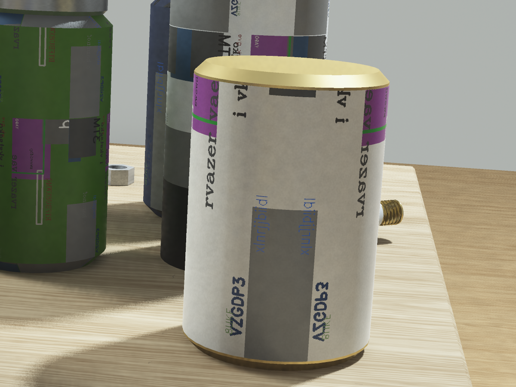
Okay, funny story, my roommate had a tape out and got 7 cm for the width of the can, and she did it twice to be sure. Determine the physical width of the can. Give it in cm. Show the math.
Physical size ≈ 7.0 cm (given)
Answer: 7.0 cm
